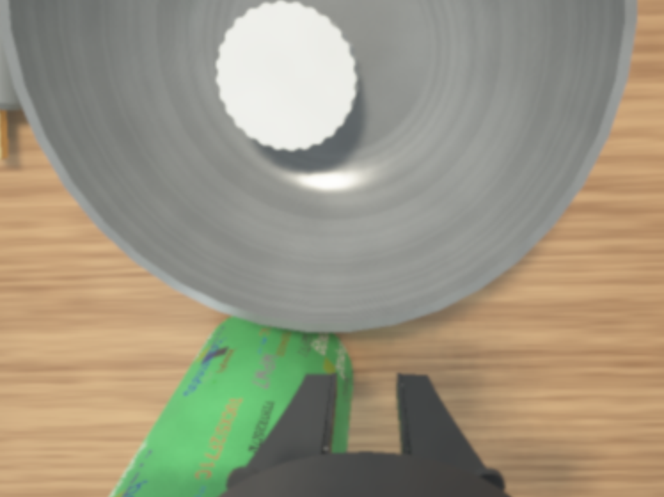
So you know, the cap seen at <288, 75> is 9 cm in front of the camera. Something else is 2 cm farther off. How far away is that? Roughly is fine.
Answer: 11 cm
